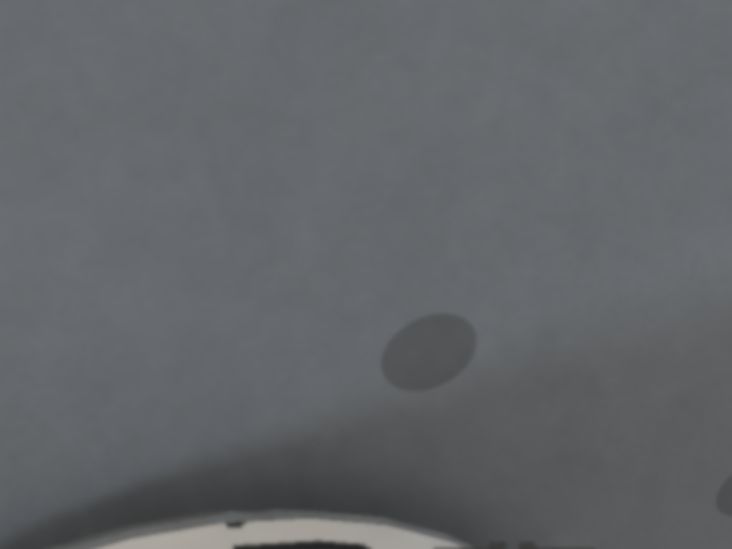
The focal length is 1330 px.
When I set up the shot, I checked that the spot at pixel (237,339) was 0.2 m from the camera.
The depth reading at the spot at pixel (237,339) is 0.2 m.
